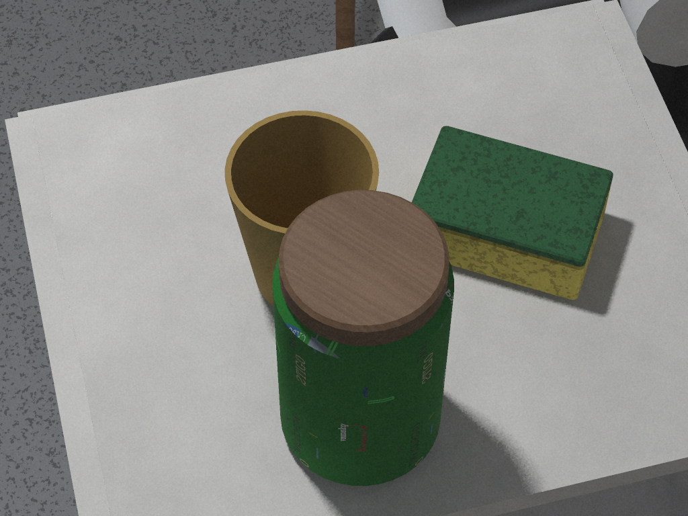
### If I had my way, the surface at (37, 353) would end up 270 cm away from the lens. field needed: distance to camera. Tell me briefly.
About 233.5 cm.

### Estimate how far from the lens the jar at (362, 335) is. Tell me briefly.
Roughly 68.2 cm.

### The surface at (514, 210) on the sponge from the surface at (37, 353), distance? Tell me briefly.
~158.8 cm

